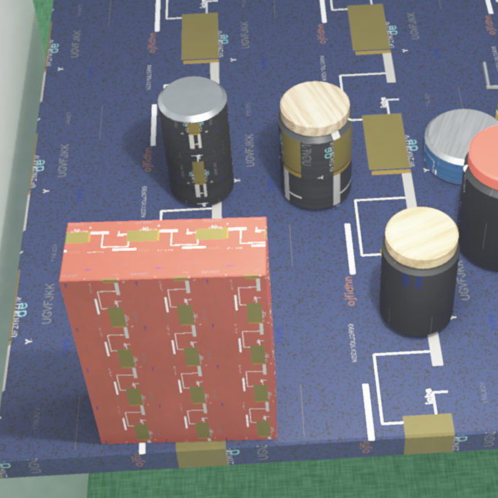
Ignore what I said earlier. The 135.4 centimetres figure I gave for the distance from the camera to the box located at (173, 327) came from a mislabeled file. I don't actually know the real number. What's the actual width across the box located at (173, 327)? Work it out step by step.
Distance from the camera ≈ 92.0 cm
Edge pixels: (73, 333), (272, 328)
Size in pixels = sqrt((272 - 73)^2 + (333 - 328)^2) = 199 px
Focal length ≈ 1200 px
Physical size = distance from the camera * size in pixels / focal length = 92.0 * 199 / 1200 = 15.3 cm
